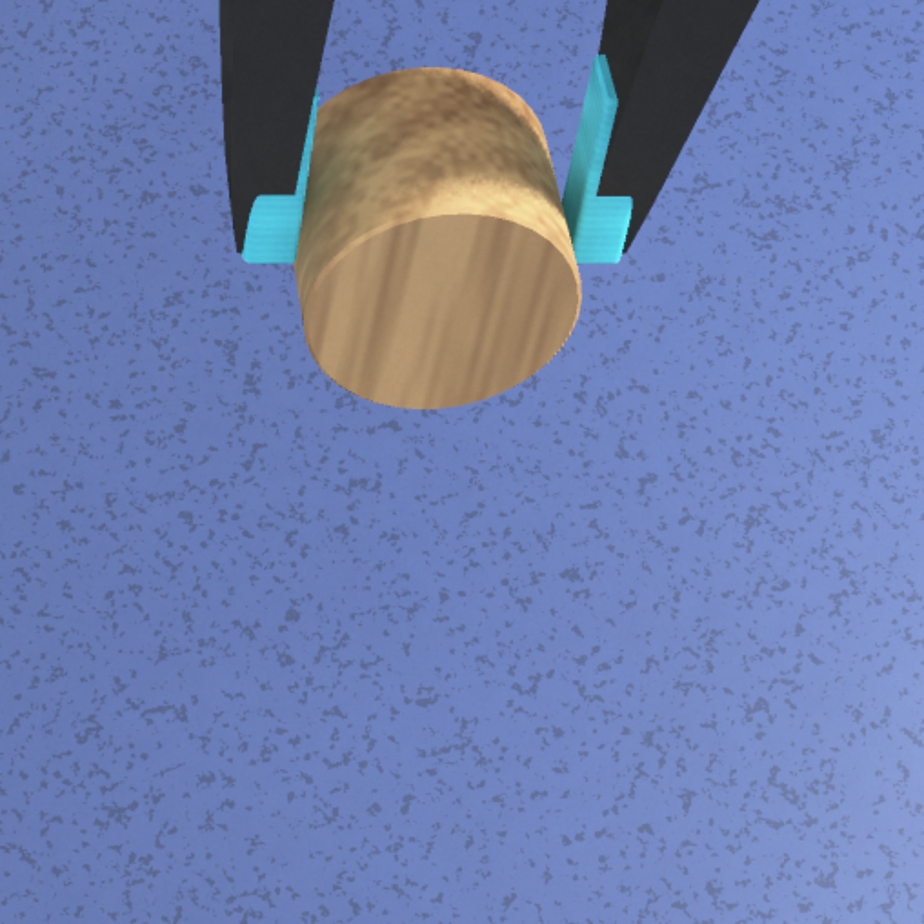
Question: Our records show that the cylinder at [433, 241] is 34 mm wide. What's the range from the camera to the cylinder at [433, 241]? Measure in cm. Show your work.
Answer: Real size = 3.4 cm (your figure)
Edge pixels: (296, 260), (563, 215)
Size in the image = sqrt((563 - 296)**2 + (260 - 215)**2) = 271 px
Focal length ~ 3060 px
Distance from the camera = focal length * real size / size in the image = 3060 * 3.4 / 271 = 38.4 cm
